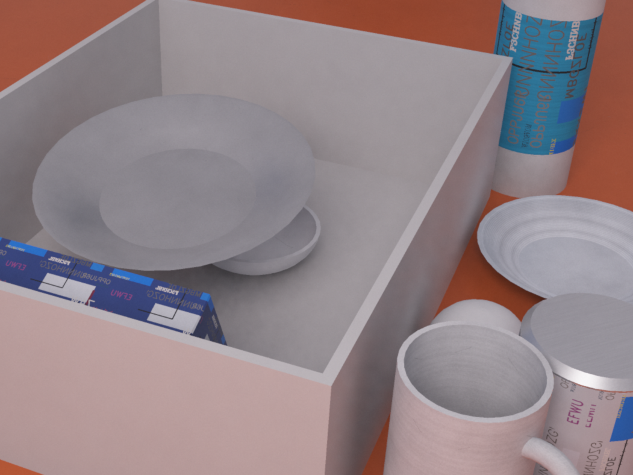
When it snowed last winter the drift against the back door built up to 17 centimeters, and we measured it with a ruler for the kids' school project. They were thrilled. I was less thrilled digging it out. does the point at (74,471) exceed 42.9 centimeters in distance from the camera yes
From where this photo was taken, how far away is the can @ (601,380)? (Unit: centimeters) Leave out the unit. 45.3
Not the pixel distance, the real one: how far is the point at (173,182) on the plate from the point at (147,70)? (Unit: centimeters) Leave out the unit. 20
